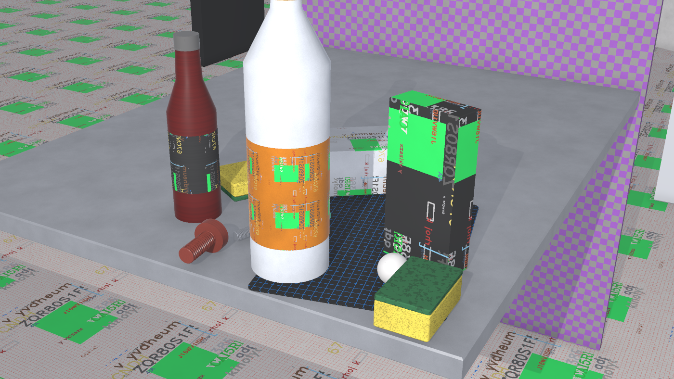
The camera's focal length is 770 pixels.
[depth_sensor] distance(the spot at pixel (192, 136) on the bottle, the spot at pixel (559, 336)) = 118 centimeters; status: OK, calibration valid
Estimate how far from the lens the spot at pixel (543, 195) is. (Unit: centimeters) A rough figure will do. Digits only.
105
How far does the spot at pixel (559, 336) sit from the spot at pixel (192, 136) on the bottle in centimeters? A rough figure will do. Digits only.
118
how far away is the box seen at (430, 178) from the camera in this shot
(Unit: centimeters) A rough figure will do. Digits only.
81
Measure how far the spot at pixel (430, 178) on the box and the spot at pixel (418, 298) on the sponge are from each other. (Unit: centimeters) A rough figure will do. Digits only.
14
